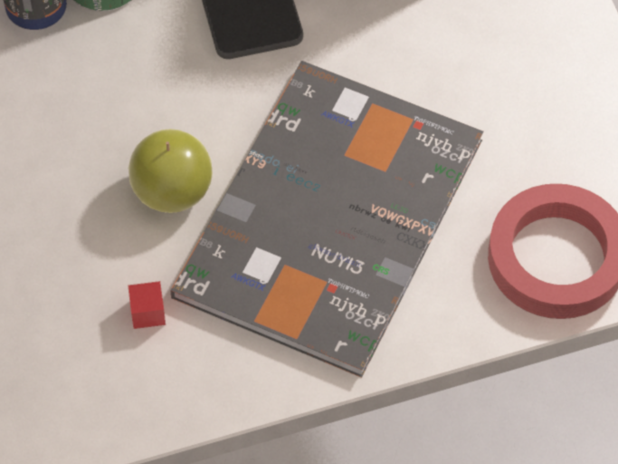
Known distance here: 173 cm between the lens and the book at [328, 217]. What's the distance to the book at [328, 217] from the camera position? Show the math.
Distance from the camera ≈ 173.0 cm (given)
So the depth is 173.0 cm.
